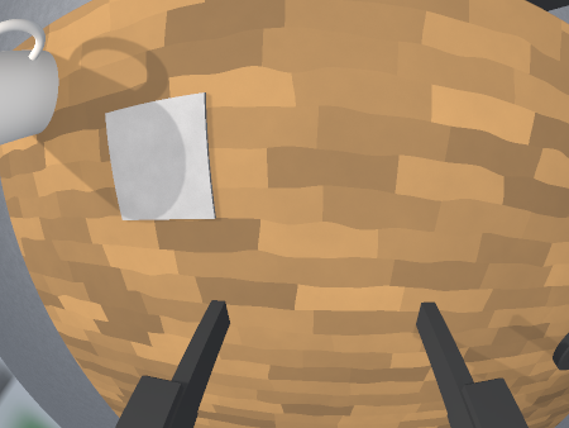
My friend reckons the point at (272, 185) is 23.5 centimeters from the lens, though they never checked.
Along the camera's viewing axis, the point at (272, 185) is 20.4 centimeters out.
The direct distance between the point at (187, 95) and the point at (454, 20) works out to 19.5 centimeters.
